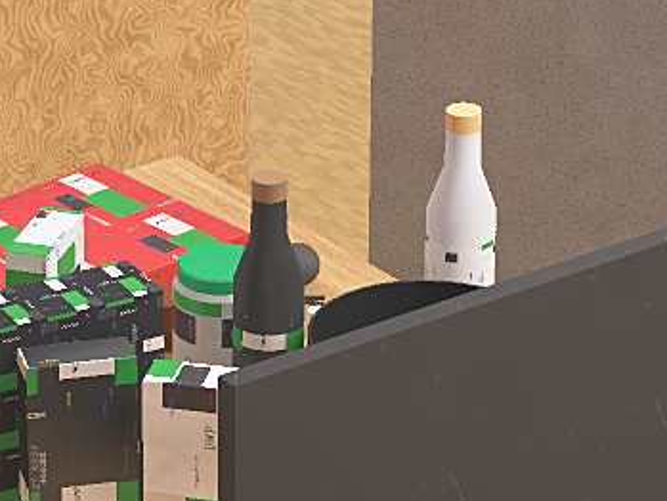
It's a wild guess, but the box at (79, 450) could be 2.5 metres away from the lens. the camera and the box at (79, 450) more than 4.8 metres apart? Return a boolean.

false

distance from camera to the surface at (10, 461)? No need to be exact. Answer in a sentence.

The camera sees the surface at (10, 461) at a depth of 3.4 metres.

